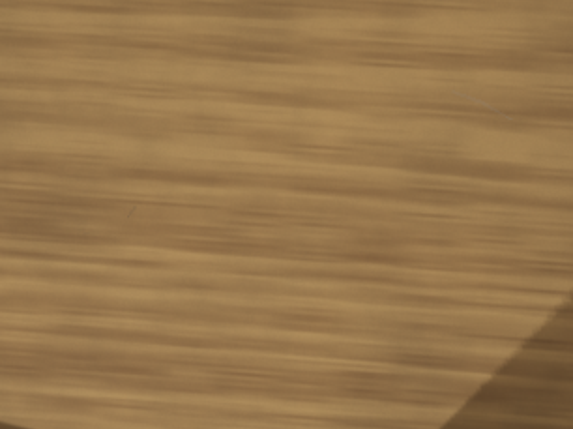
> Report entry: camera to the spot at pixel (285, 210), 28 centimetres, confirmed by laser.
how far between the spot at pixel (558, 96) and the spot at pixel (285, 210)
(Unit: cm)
13.7 centimetres
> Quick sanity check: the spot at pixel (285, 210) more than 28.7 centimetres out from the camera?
nope
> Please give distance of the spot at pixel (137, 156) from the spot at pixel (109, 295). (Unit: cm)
6.7 centimetres
